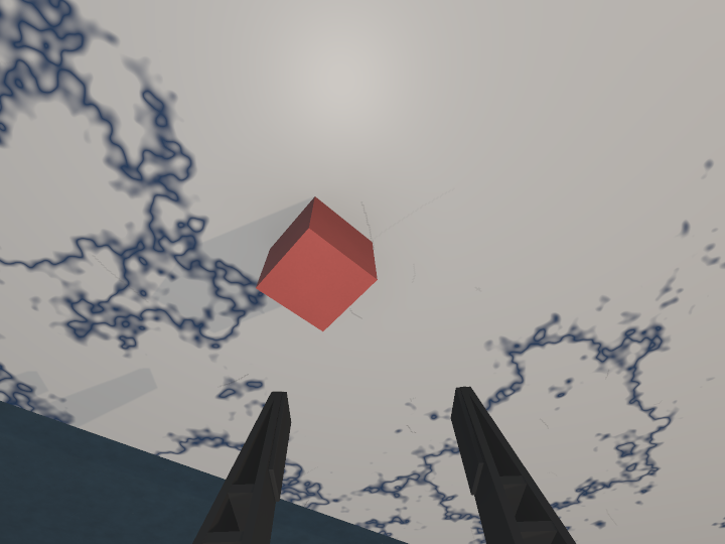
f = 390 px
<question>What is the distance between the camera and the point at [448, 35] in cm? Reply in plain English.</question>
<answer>The range from the camera to the point at [448, 35] is 13.5 centimeters.</answer>
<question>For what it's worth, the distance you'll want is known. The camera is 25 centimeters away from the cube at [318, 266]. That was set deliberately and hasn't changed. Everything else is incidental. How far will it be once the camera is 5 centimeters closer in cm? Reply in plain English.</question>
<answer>That comes to 20 centimeters.</answer>
